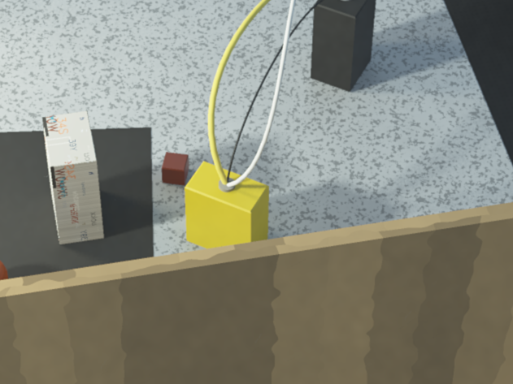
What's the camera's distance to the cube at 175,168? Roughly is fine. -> 229 cm
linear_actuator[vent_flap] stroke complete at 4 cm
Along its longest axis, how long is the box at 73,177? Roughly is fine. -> 18 cm
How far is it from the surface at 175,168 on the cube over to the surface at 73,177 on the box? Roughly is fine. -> 20 cm
